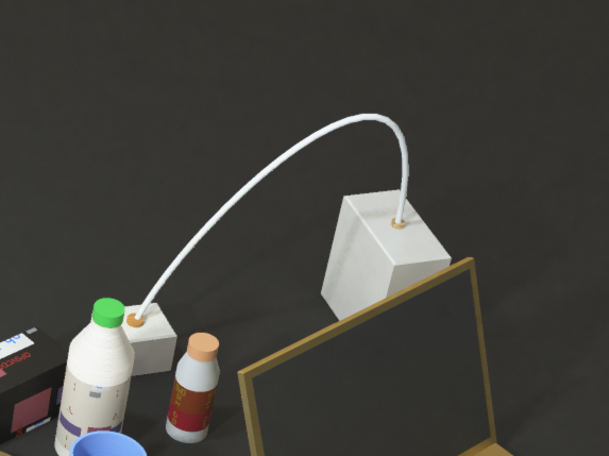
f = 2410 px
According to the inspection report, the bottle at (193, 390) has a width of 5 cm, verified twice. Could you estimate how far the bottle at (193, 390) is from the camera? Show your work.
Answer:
Real size ≈ 5.0 cm (from the question)
Edges: (174, 383), (215, 391)
Size in pixels = √((215 − 174)² + (391 − 383)²) = 42 px
Distance = focal length × real size / size in pixels = 2410 × 5.0 / 42 = 286.9 cm
